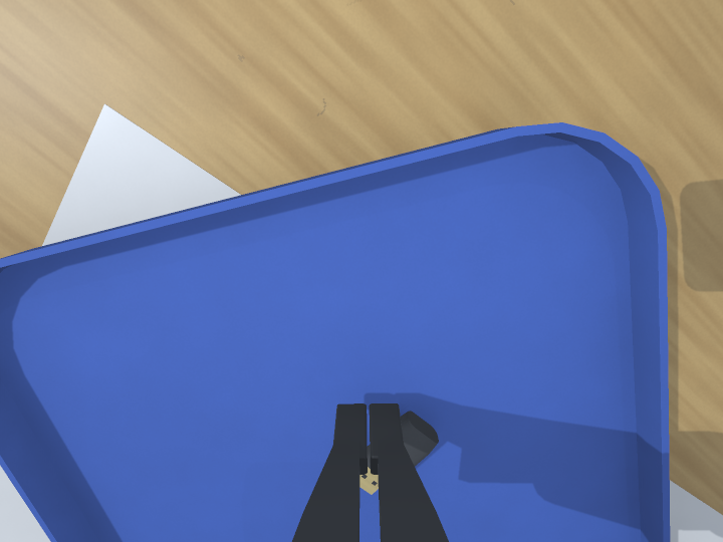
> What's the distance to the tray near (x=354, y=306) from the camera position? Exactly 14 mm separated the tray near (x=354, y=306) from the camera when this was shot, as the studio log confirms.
About 14.2 cm, going by the photo. Is 14 mm a typo?
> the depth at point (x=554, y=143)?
12.3 cm
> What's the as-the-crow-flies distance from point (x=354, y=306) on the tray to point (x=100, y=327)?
9.7 cm
